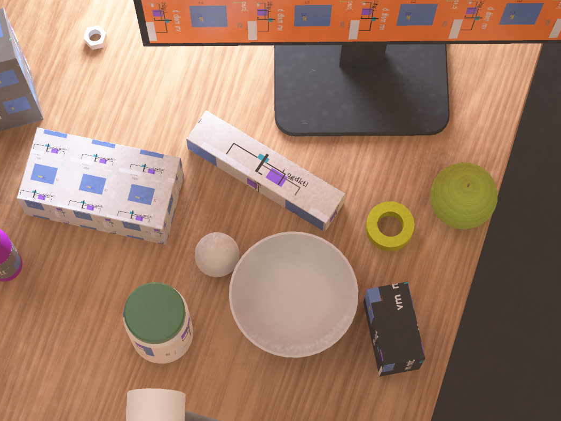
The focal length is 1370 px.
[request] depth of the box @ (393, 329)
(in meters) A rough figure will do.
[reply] I'd say 1.6 metres.
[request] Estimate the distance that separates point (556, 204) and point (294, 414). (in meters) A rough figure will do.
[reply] It comes to 1.1 metres.
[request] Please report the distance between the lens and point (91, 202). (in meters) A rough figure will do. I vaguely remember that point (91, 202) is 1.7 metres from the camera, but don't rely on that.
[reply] Its depth is about 1.6 metres.
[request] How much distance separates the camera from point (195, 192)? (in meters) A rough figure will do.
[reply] 1.7 metres or so.
